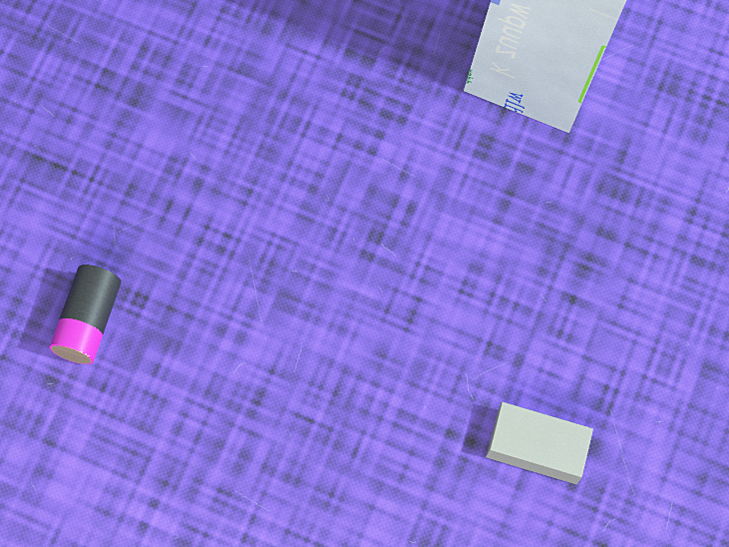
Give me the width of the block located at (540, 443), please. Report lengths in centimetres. 3.1
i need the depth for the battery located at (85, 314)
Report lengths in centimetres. 110.2
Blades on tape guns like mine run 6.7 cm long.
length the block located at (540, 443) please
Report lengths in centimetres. 5.1
